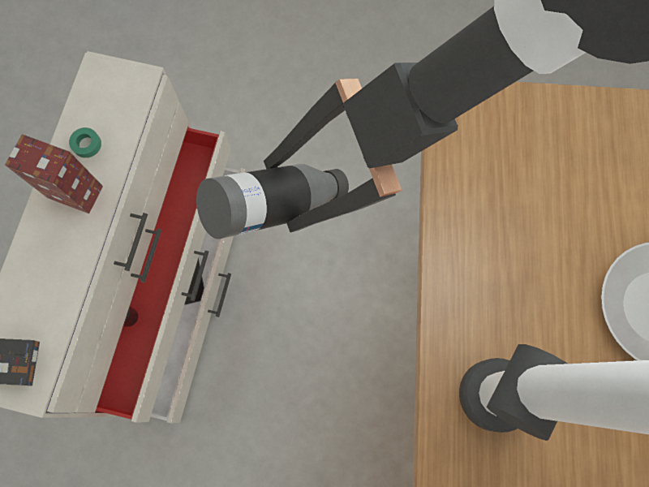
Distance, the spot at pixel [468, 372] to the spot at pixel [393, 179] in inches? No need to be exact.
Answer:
About 18 inches
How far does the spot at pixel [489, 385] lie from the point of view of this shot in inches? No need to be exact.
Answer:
About 30 inches
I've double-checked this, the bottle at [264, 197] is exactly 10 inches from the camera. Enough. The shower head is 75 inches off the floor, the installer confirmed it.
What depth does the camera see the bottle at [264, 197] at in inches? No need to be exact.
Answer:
10 inches
